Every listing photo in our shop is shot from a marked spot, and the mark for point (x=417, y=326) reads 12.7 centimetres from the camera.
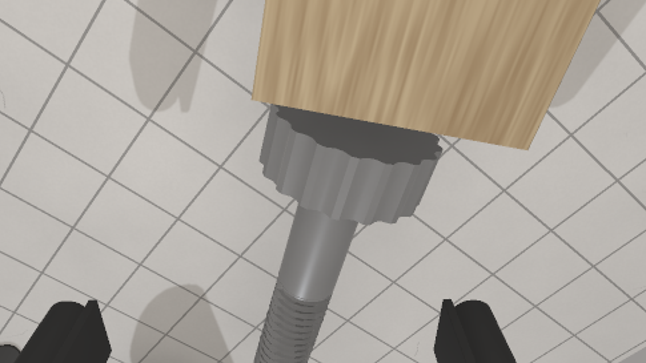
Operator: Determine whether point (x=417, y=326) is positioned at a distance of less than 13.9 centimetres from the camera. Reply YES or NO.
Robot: YES
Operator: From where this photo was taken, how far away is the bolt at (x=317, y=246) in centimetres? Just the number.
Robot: 8.6
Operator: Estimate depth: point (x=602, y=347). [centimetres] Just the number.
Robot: 13.4
